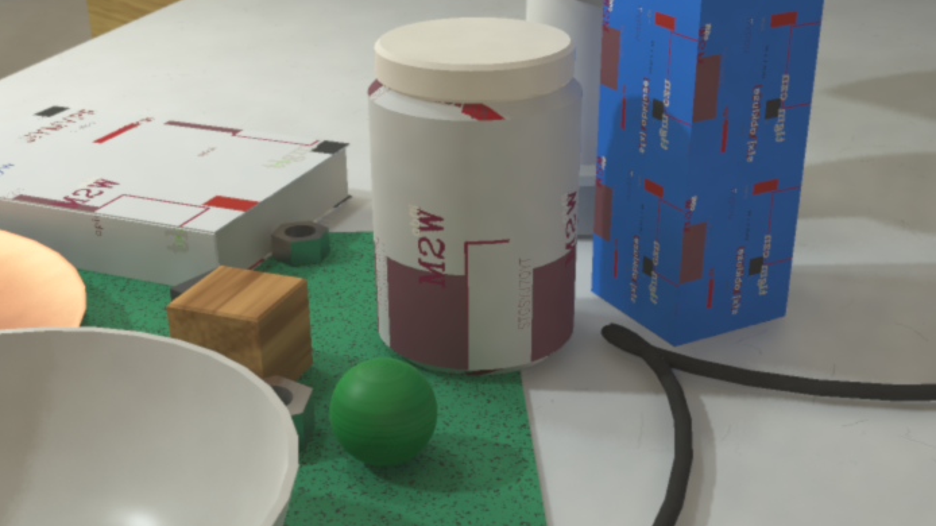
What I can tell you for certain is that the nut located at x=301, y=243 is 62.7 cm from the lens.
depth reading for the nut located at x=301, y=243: 62.7 cm.
